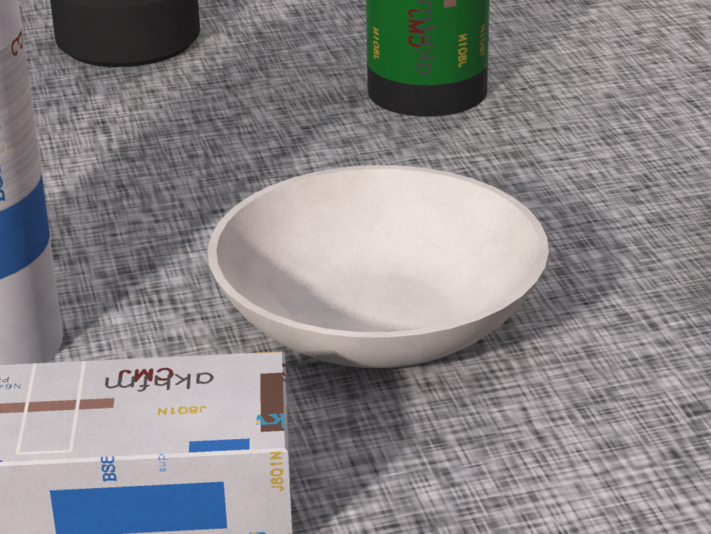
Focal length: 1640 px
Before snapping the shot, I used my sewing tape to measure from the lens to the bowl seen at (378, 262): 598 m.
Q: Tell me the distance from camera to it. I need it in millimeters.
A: I think there's been a mix-up: it looks like 598mm, not 598 m.
